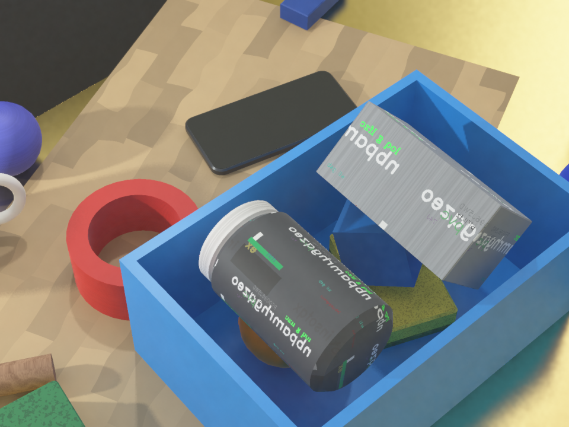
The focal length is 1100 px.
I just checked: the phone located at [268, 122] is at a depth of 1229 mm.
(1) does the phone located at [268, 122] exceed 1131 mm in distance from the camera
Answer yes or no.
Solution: yes
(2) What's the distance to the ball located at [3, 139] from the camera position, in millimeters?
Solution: 1128 mm
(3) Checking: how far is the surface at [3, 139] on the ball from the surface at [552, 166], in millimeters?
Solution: 588 mm
